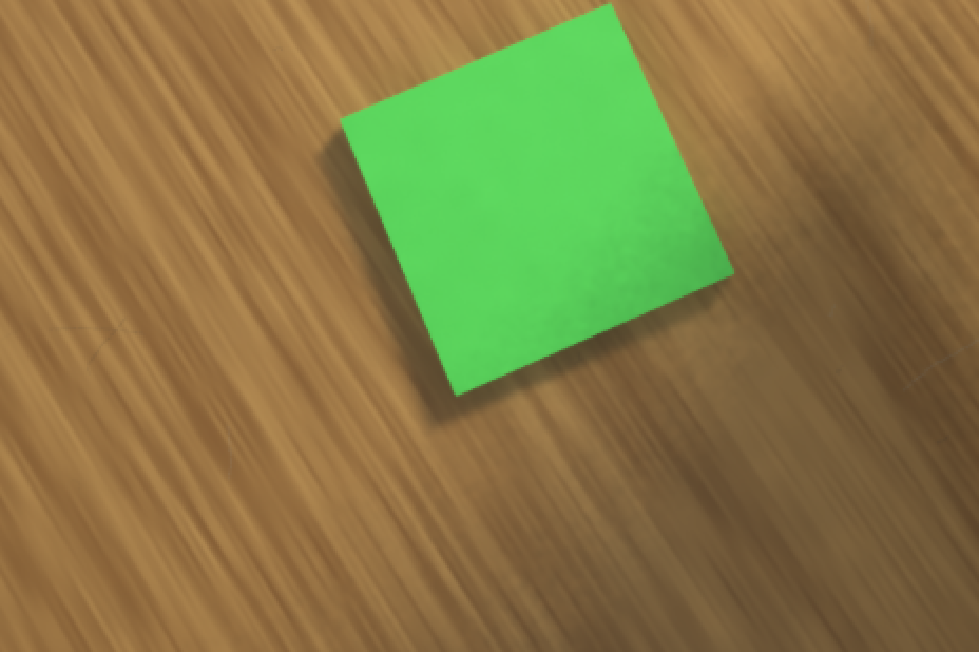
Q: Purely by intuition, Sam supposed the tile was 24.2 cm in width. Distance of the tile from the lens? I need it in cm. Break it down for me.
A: True span ≈ 6.1 cm
Endpoints: (398, 257), (671, 139)
Apparent span = √((671 - 398)² + (257 - 139)²) = 297 px
Focal length ≈ 1230 px
Distance from the camera = focal length · true span / apparent span = 1230 · 6.1 / 297 = 25.3 cm
